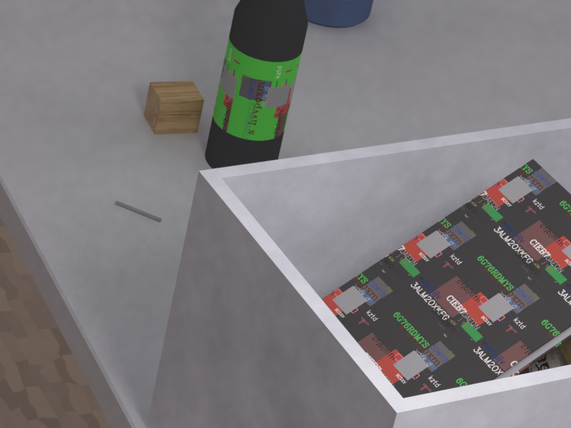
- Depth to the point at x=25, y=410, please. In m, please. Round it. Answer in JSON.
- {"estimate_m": 2.8}
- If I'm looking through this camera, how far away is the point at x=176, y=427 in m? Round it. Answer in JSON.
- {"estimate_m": 1.8}
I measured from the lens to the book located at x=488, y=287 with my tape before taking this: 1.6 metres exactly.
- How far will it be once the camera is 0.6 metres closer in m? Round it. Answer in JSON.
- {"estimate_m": 1}
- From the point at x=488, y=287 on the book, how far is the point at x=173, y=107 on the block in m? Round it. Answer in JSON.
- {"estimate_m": 0.5}
